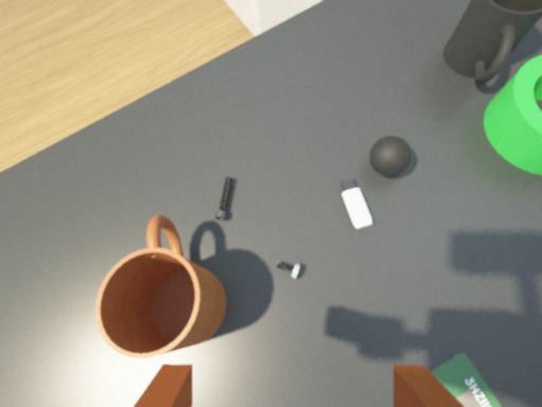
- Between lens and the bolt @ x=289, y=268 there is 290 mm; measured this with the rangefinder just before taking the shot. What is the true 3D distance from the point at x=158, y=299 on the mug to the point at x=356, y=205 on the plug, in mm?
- 210 mm
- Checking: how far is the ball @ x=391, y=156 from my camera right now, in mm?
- 292 mm
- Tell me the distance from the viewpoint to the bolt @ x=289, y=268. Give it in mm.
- 290 mm
